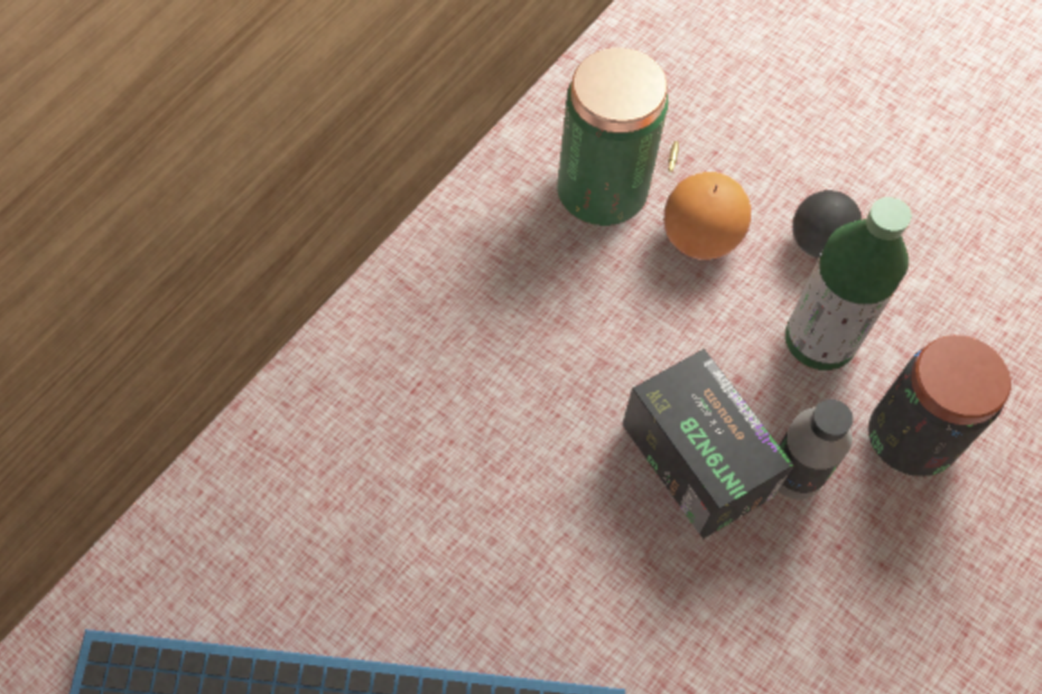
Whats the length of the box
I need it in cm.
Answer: Around 13.4 cm, longest side.
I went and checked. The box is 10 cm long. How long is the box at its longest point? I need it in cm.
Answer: 10 cm end to end.
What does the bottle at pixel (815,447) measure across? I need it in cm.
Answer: 3.4 cm wide.
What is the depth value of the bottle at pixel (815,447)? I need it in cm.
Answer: 67.7 cm from the camera.
